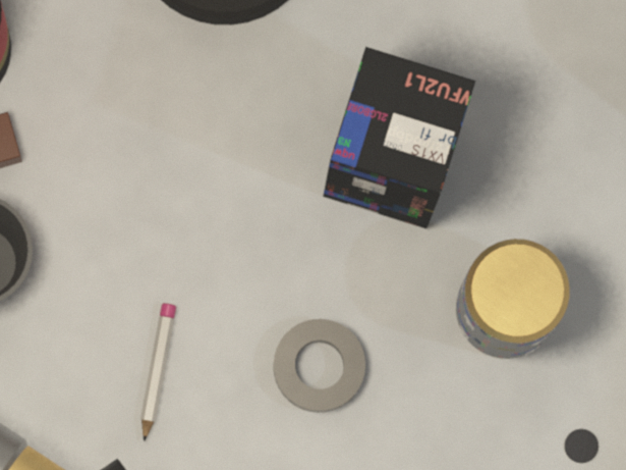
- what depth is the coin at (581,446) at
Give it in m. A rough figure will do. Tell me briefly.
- 3.1 meters, roughly.
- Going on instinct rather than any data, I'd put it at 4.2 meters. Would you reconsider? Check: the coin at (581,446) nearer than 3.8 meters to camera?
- yes
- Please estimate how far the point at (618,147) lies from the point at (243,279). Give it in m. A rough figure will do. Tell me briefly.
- roughly 0.3 meters
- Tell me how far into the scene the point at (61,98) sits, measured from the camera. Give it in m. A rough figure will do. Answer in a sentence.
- It's about 3.2 meters away.
